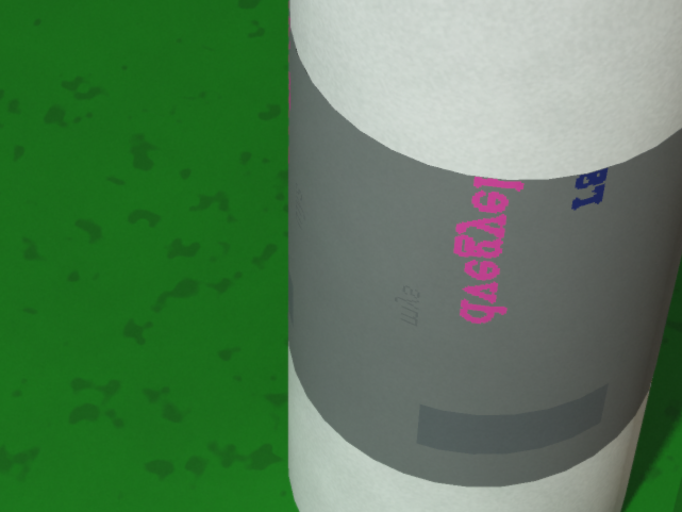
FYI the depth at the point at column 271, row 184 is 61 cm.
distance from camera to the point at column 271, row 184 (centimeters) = 61
